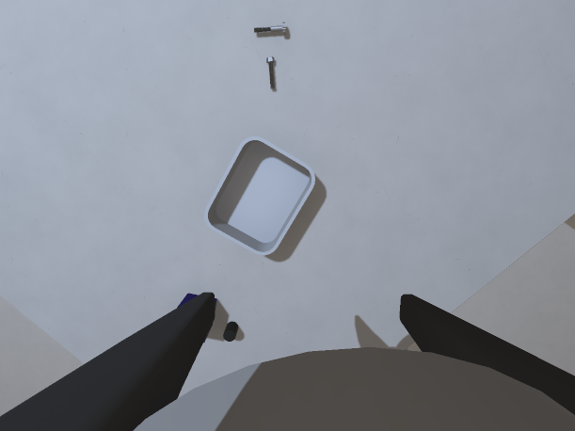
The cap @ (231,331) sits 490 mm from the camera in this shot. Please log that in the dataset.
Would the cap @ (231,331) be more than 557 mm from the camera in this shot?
no
